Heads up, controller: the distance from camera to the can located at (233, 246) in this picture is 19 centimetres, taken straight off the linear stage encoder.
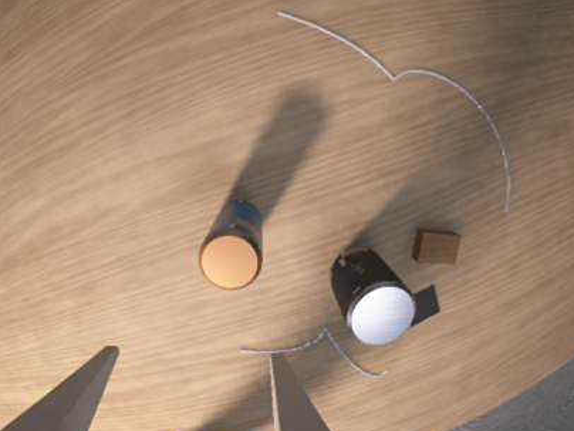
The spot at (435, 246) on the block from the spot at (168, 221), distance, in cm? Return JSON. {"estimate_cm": 24}
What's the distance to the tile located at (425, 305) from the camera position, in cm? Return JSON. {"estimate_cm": 32}
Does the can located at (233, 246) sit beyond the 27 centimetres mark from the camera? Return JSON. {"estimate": false}
